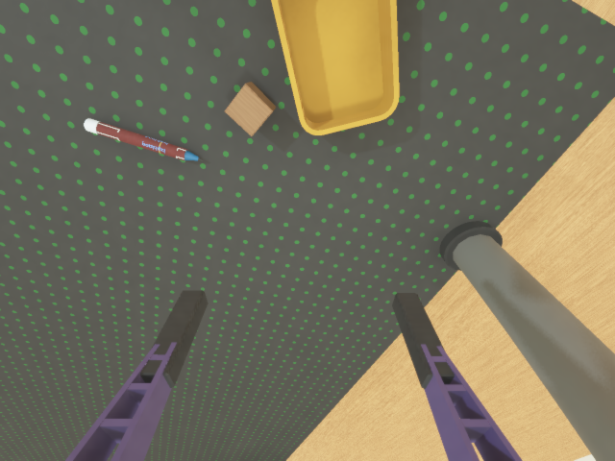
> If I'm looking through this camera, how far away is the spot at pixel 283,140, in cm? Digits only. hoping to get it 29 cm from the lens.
33
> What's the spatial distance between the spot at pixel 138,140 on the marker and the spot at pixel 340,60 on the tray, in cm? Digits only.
26
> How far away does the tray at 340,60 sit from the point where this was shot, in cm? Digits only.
28
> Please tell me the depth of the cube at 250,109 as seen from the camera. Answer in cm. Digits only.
27
